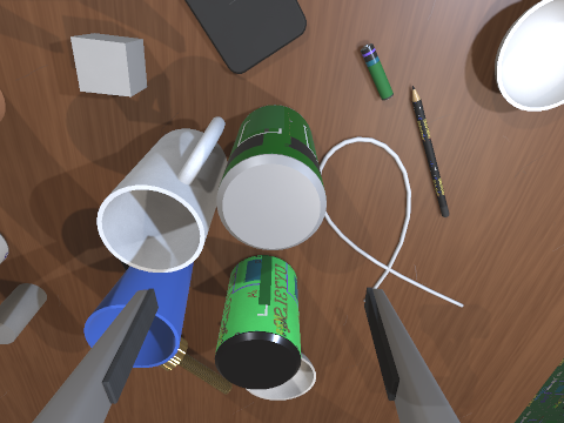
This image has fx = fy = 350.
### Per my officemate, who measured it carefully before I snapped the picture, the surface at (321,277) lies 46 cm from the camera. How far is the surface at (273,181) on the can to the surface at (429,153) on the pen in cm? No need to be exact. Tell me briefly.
21 cm

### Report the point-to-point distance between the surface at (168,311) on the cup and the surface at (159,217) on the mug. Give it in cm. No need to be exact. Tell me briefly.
I get 9 cm.

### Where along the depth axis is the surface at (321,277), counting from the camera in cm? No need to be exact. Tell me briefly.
The camera is 46 cm from the surface at (321,277).

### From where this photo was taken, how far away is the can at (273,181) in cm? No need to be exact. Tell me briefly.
It's 23 cm away.

